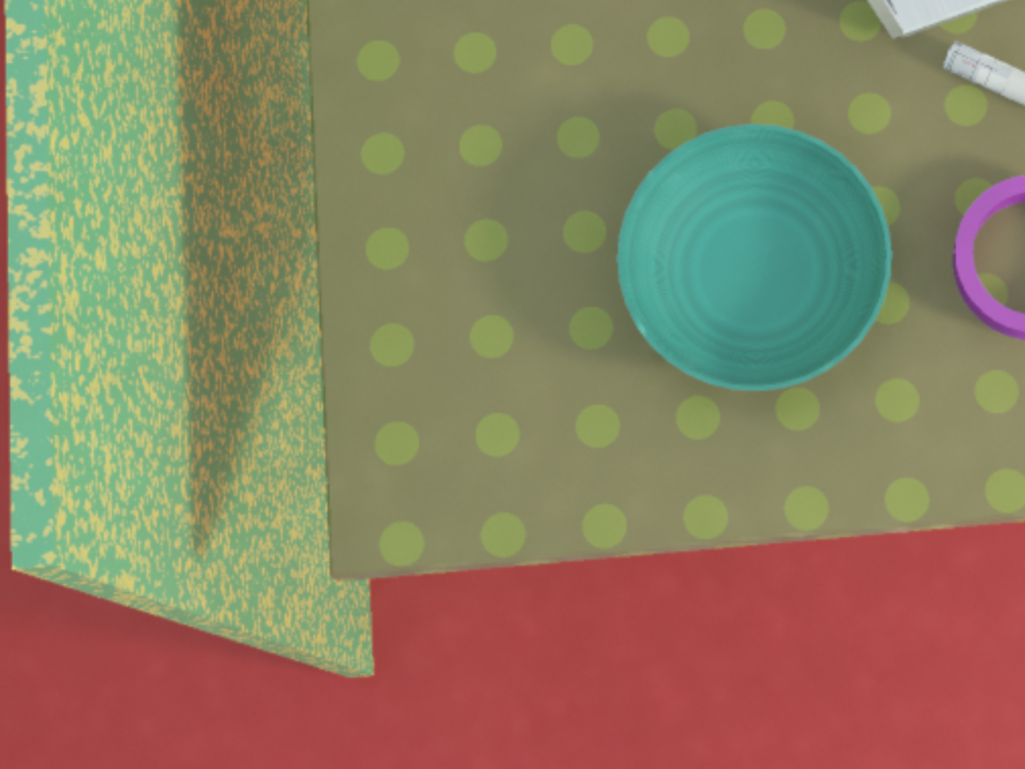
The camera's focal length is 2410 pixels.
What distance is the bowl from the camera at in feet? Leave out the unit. 4.8
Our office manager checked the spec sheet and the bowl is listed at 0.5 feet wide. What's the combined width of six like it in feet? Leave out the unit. 3
